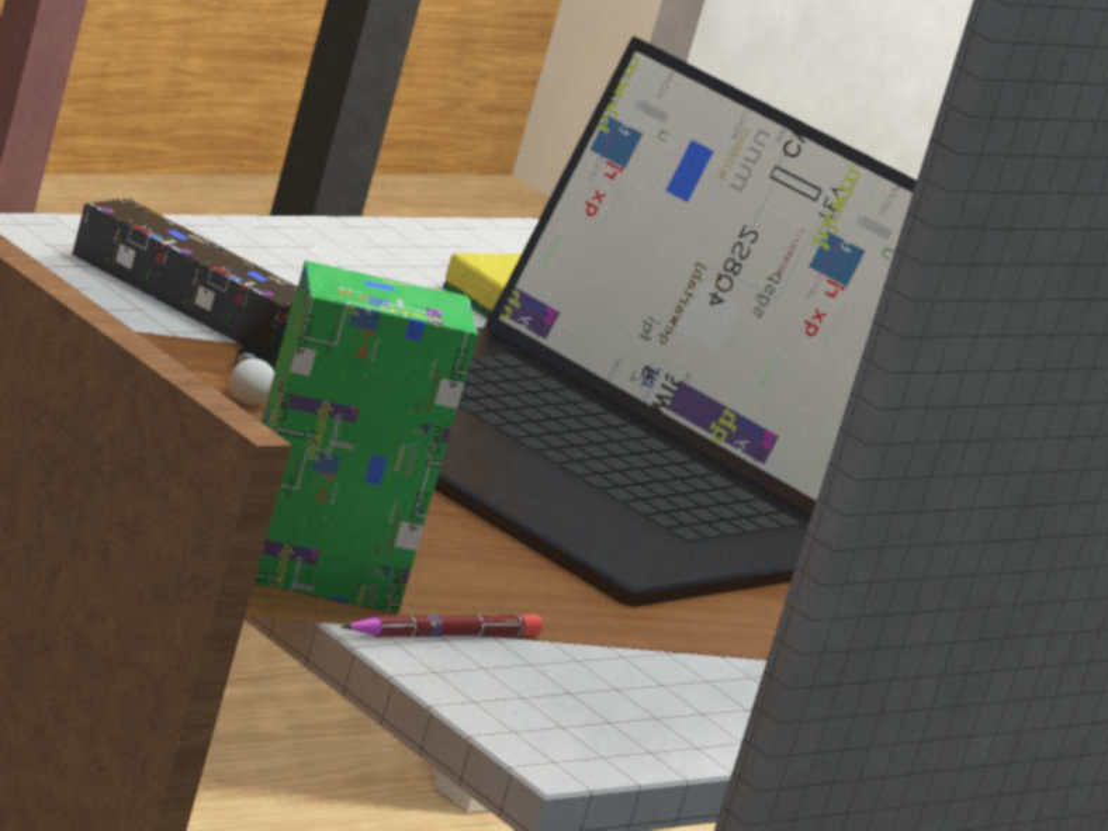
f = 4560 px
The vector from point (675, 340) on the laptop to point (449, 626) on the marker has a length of 0.46 metres.
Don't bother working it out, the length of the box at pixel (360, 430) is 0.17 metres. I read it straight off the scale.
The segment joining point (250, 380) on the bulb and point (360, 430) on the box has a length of 0.27 metres.
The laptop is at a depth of 2.76 metres.
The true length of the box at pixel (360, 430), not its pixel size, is 0.17 metres.
